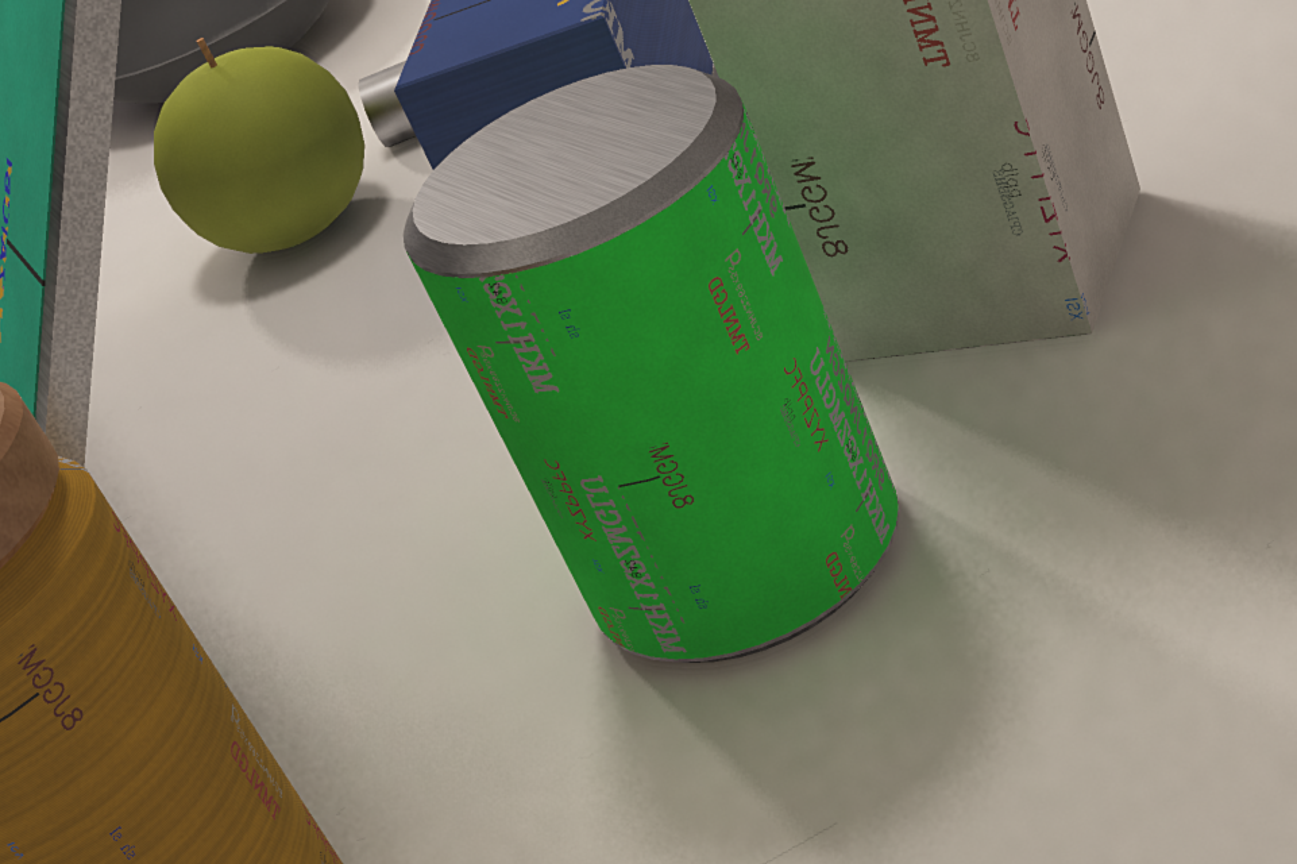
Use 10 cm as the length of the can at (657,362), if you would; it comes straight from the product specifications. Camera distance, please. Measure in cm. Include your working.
Real size = 10.0 cm (from the question)
Edges: (535, 99), (802, 632)
Apparent size = √((802 - 535)² + (632 - 99)²) = 596 px
Focal length ≈ 2070 px
Depth = focal length · real size / apparent size = 2070 · 10.0 / 596 = 34.7 cm
